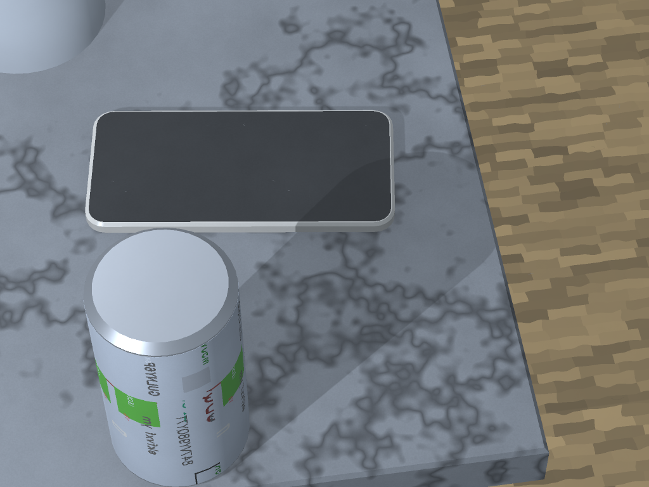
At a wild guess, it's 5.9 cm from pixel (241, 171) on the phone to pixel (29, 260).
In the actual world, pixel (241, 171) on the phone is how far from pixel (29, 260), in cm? roughly 11.9 cm
